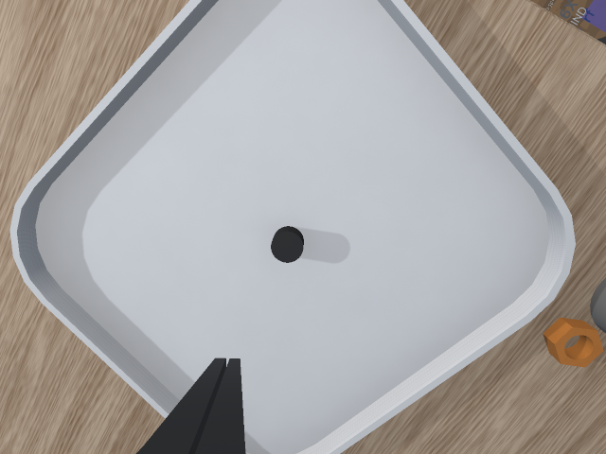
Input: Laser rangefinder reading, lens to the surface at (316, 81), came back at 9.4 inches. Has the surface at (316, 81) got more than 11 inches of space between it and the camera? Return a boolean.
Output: false
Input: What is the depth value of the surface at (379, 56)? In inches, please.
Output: about 9.2 inches
